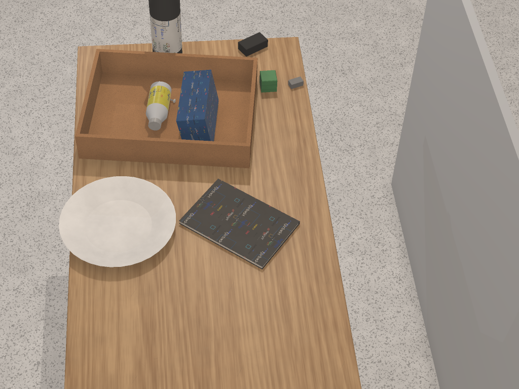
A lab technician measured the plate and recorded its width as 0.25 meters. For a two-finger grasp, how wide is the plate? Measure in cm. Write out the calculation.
Physical span ≈ 25.0 cm (your figure)
There's nothing to calculate: the width is 25.0 cm.
